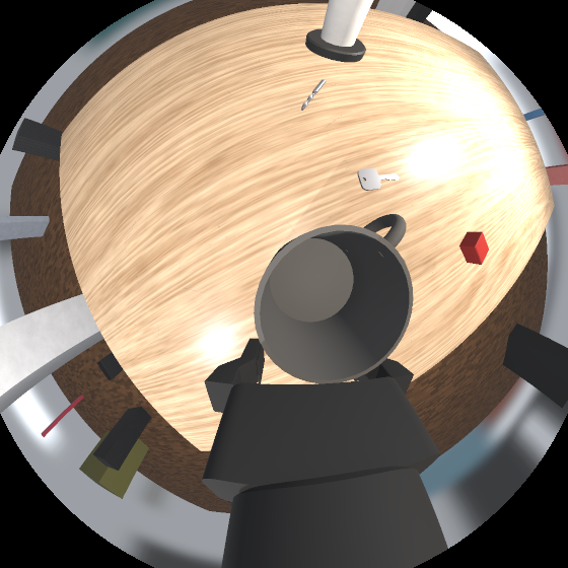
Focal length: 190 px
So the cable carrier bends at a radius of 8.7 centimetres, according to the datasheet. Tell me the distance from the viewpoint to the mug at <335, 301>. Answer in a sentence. The range from the camera to the mug at <335, 301> is 19.3 centimetres.
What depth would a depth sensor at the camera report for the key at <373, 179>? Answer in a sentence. In camera coordinates, the key at <373, 179> has a depth of 16.9 centimetres.
